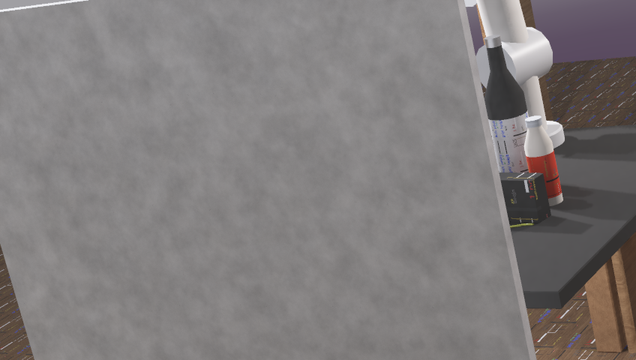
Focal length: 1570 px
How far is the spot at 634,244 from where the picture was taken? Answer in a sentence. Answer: The camera sees the spot at 634,244 at a depth of 4.46 m.
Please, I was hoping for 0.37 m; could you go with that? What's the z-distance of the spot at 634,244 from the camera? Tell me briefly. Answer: The depth of the spot at 634,244 is 4.46 m.
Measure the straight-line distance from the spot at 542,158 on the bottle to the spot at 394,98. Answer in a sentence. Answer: The straight-line distance between the spot at 542,158 on the bottle and the spot at 394,98 is 0.61 m.
